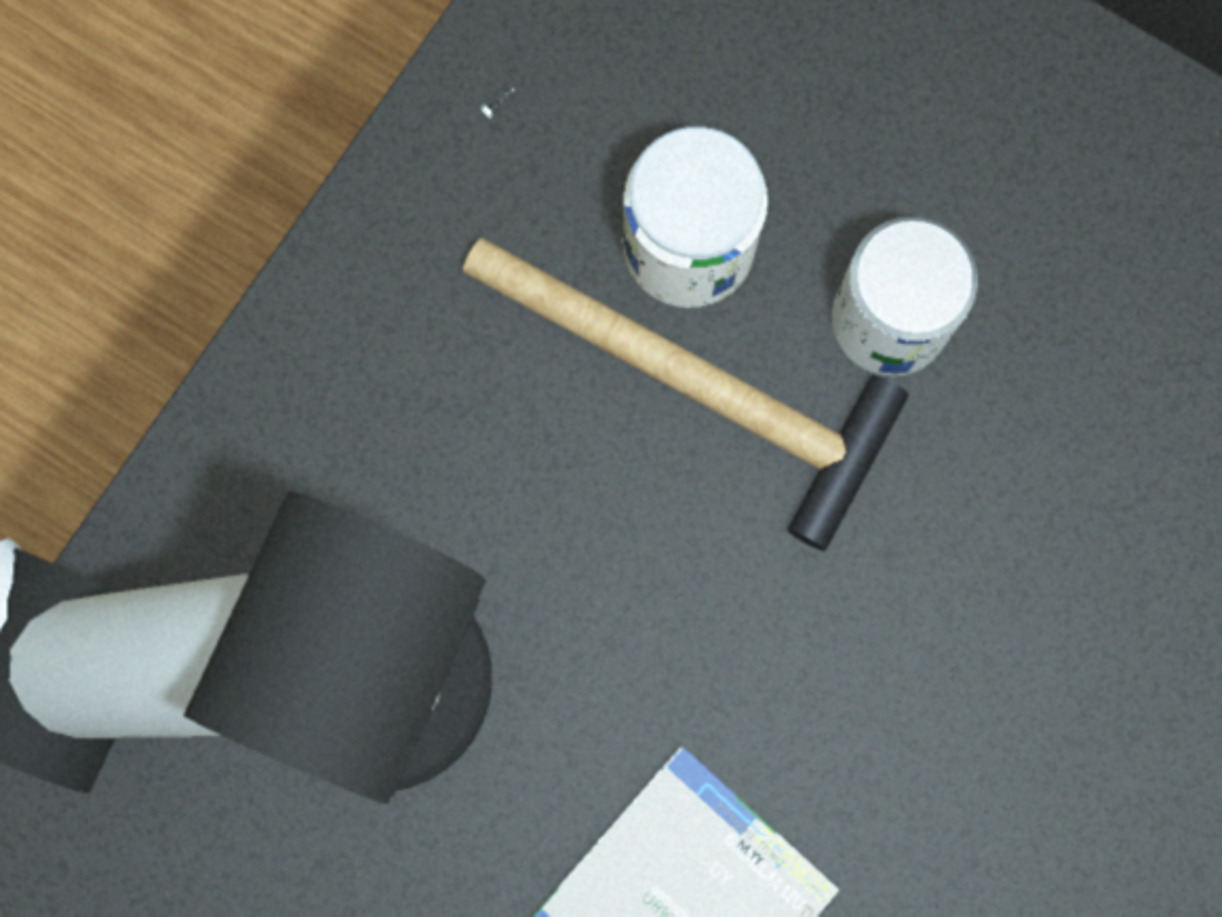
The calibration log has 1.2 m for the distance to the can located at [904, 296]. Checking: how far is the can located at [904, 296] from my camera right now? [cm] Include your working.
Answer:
Depth = 120.0 cm (as stated)
So the depth is 120.0 cm.
